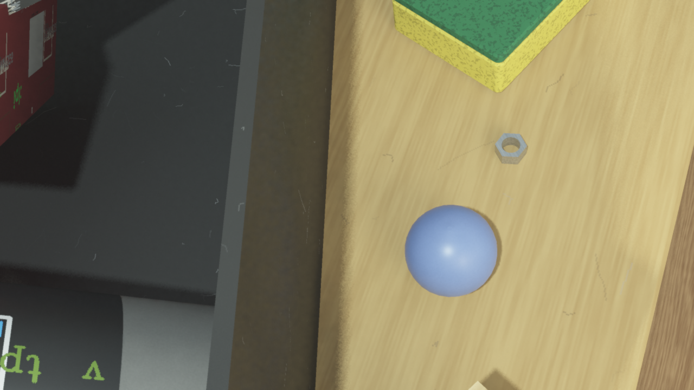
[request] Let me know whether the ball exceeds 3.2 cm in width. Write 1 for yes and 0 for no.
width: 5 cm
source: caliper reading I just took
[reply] 1
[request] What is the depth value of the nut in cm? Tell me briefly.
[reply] The camera is 71.3 cm from the nut.
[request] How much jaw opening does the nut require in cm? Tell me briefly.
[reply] 1.9 cm wide.
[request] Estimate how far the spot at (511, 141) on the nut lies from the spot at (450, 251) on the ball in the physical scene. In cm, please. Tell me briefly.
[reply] Straight line: 11.4 cm.
